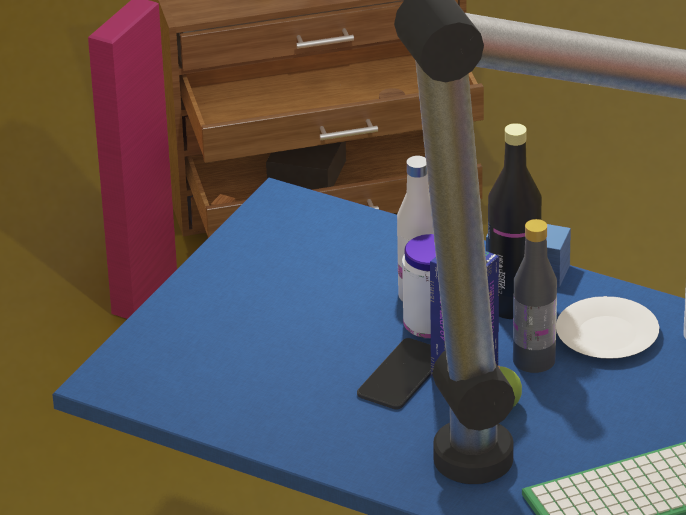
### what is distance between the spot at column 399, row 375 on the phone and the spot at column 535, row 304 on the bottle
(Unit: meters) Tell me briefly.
~0.22 m

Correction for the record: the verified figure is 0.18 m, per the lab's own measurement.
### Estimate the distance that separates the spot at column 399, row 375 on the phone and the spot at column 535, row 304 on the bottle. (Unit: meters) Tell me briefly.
Based on your figure, 0.18 m.

